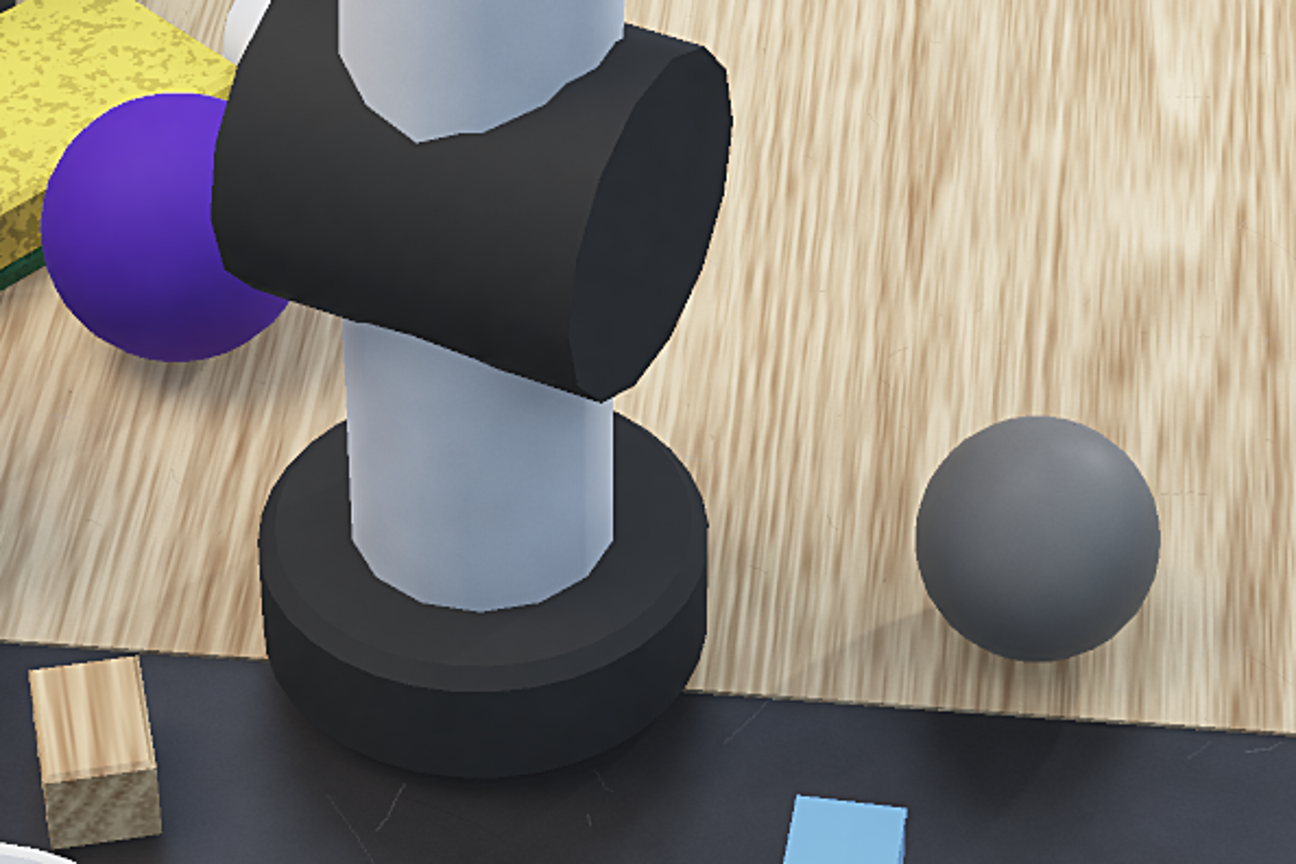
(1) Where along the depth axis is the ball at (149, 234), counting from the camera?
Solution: Close to 1095mm.
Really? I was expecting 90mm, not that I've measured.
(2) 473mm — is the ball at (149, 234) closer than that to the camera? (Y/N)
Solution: N
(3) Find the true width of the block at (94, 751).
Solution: Looks like 24mm.
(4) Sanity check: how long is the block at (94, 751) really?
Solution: About 40mm, I think.
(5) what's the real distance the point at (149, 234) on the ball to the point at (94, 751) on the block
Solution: Straight line: 146mm.
